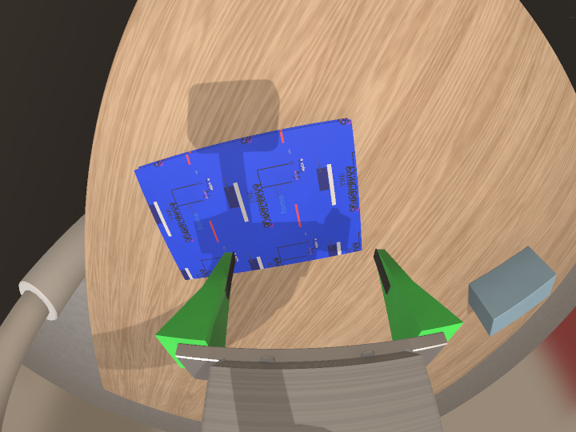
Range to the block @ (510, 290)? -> 25.9 centimetres
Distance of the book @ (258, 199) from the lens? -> 22.2 centimetres
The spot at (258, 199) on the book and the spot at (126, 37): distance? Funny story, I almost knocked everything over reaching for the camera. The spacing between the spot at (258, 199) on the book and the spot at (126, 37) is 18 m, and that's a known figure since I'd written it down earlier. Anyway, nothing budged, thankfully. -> Roughly 18.5 centimetres. The 18 m figure must have the wrong number or unit.
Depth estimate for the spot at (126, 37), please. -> 15.4 centimetres
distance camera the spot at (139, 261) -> 26.3 centimetres
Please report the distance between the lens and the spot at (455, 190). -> 23.6 centimetres
